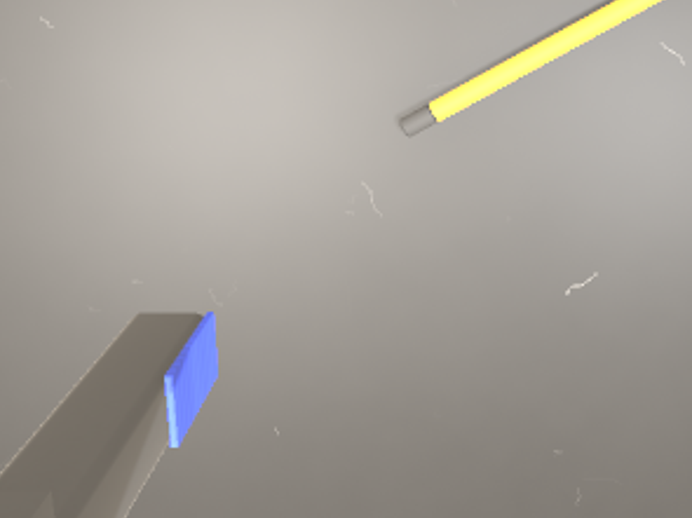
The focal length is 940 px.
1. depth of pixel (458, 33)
35cm
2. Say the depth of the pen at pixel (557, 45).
34cm
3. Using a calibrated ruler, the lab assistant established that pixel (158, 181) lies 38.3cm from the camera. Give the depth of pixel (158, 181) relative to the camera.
38.3cm
